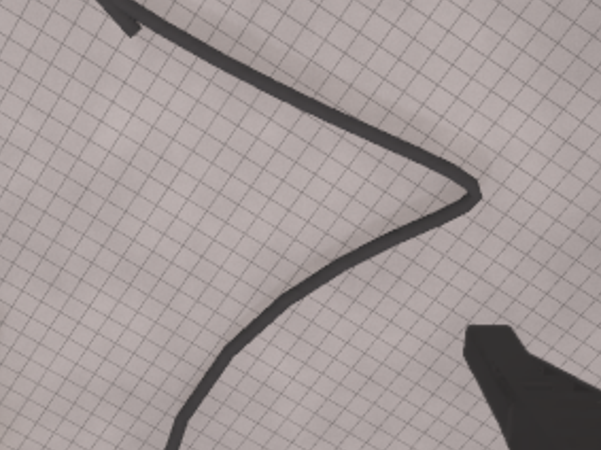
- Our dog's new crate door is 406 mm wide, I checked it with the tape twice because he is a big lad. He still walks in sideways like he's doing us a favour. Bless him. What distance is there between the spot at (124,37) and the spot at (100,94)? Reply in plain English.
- Roughly 22 mm.
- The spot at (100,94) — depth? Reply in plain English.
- Maybe 231 mm.
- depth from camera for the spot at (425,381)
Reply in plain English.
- About 288 mm.
